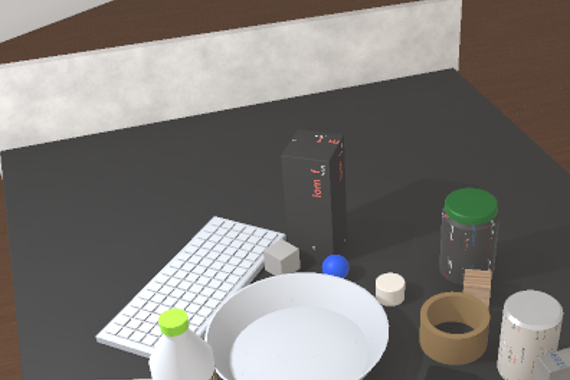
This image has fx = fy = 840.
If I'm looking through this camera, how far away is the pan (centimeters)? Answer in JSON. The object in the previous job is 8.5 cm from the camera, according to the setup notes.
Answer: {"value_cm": 112.6}
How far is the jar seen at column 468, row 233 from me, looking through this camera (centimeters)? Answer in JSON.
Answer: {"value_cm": 117.9}
